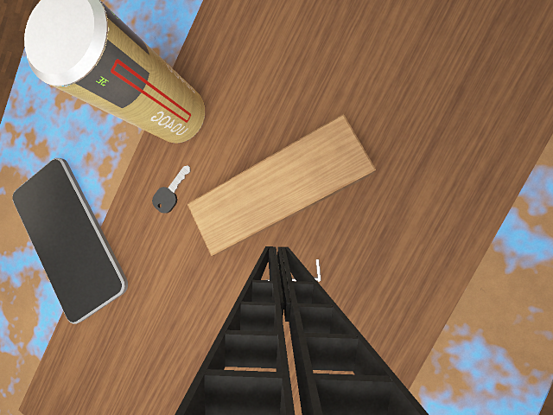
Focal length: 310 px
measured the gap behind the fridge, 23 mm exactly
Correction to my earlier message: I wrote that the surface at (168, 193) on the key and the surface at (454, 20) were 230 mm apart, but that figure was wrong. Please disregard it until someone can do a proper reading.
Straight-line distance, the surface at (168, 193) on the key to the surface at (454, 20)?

Approximately 266 mm.

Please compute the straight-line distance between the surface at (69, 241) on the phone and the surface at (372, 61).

Approximately 318 mm.

